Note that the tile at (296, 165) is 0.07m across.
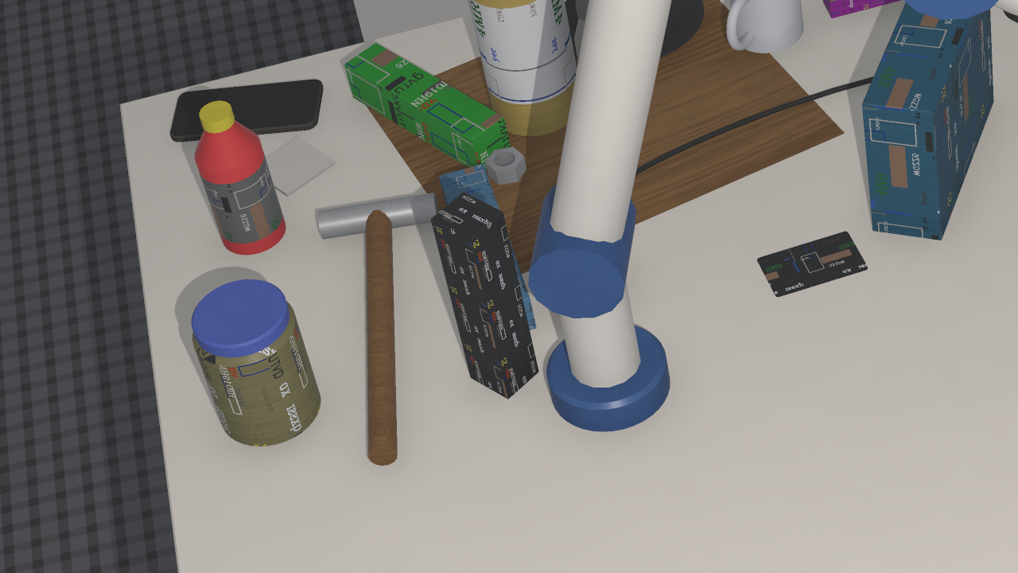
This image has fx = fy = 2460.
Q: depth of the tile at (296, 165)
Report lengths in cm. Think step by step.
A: True span = 7.0 cm (your figure)
Edges: (273, 179), (316, 150)
Span in pixels = sqrt((316 - 273)**2 + (179 - 150)**2) = 52 px
Depth = focal length * true span / span in pixels = 2460 * 7.0 / 52 = 331.2 cm
